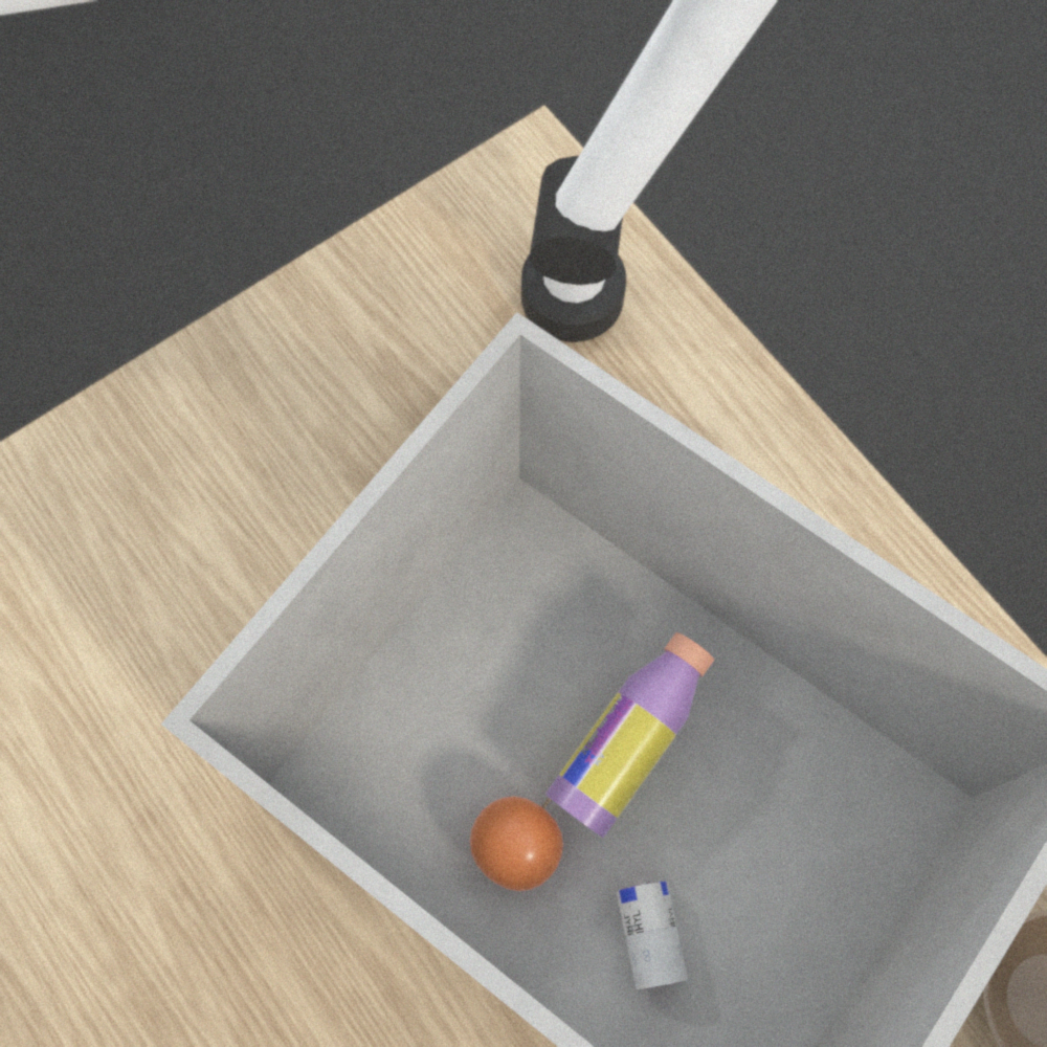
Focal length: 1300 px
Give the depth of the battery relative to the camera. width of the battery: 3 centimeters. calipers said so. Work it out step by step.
True size = 3.0 cm (your figure)
Opposite edges: (627, 939), (677, 929)
Apparent size = sqrt((677 - 627)**2 + (939 - 929)**2) = 51 px
Depth = focal length * true size / apparent size = 1300 * 3.0 / 51 = 76.5 cm
